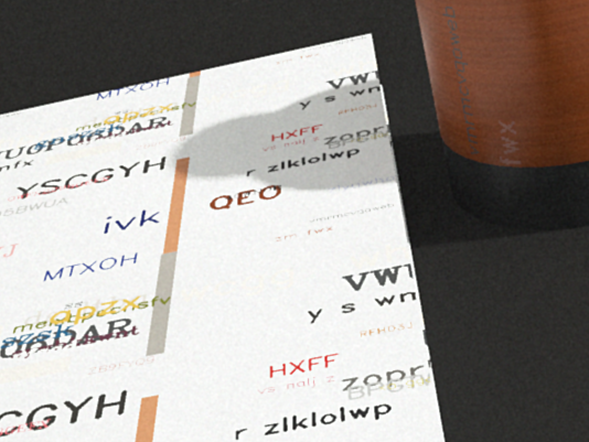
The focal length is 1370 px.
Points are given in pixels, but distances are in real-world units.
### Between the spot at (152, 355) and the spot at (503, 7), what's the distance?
Approx. 94 millimetres

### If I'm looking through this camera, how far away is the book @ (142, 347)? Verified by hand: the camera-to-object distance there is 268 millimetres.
268 millimetres

